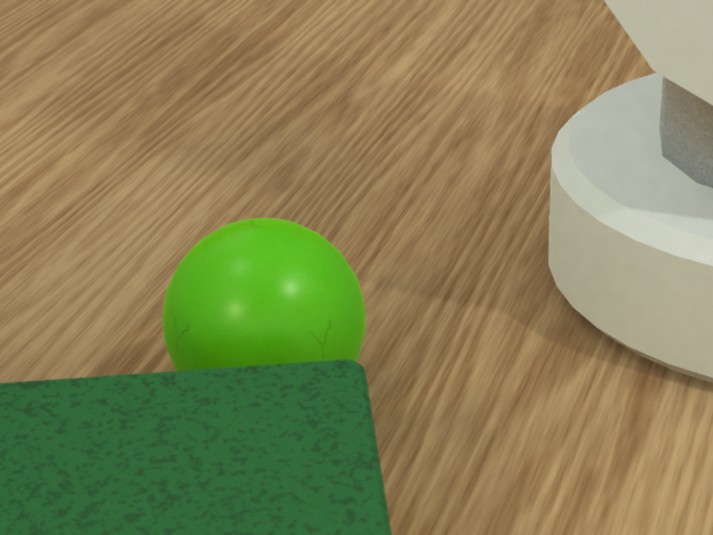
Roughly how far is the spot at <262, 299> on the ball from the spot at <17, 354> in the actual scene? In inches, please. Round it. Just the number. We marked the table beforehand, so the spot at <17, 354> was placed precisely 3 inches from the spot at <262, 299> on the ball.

3

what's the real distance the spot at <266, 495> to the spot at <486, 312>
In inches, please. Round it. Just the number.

5

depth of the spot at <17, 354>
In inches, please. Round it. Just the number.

13

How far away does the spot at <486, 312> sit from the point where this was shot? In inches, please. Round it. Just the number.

14

